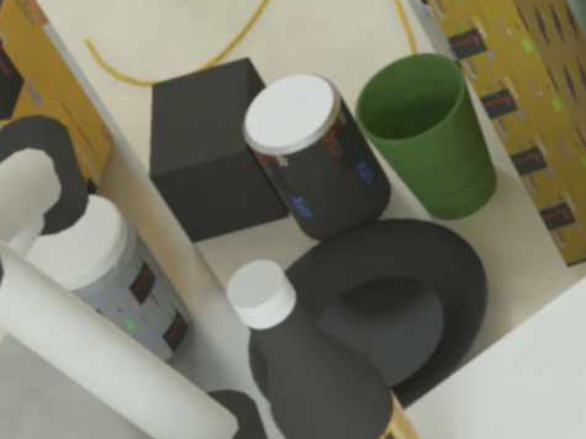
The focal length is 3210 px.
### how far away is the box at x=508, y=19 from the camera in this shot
2.04 m.

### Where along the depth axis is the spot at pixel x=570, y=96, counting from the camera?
2.15 m.

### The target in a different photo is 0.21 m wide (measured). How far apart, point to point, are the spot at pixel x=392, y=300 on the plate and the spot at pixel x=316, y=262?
0.07 m.

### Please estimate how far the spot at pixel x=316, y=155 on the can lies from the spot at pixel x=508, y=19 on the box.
0.25 m.

